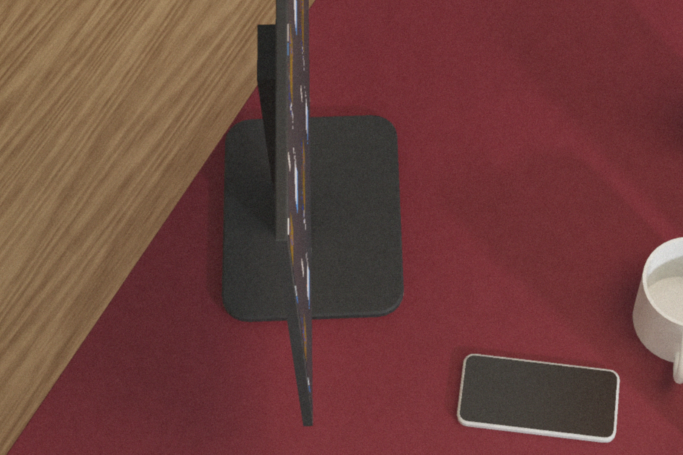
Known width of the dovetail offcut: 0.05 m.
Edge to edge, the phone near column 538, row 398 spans 0.07 m.
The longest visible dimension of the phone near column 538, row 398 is 0.14 m.
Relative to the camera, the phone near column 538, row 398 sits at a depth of 1.47 m.
